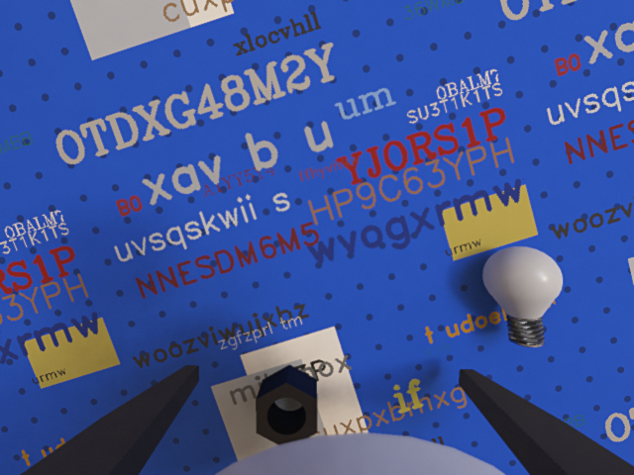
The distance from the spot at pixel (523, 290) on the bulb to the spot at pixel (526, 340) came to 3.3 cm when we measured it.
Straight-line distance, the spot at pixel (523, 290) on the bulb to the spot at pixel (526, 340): 3.3 cm.
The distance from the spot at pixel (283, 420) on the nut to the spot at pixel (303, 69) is 21.1 cm.
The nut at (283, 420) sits 15.6 cm from the camera.
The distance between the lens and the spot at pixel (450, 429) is 16.6 cm.
